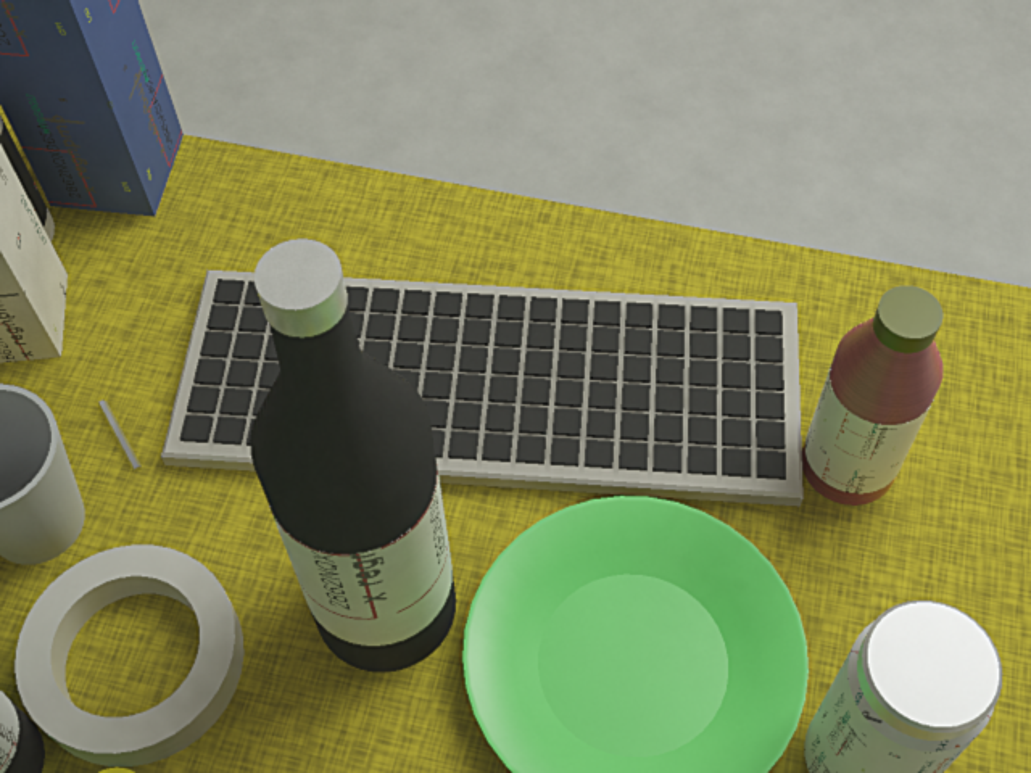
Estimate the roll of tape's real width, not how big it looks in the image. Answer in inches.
4.3
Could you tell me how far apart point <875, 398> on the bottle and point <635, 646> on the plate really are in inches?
7
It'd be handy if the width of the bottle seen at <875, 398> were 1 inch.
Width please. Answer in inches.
2
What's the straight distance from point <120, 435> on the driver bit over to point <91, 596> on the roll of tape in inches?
4.1
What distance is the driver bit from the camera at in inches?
30.5
